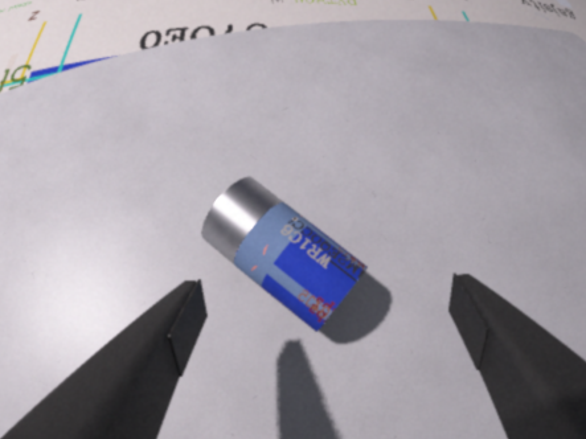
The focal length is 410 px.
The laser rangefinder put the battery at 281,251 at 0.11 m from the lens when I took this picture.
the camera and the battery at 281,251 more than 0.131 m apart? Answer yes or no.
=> No
